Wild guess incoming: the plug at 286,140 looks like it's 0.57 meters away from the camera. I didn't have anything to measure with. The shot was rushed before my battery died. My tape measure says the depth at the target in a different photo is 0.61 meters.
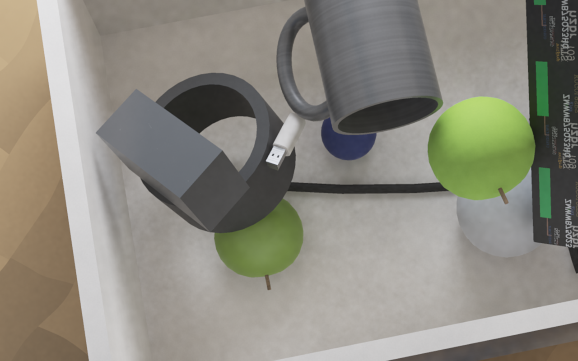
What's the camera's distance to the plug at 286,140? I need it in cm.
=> 62.4
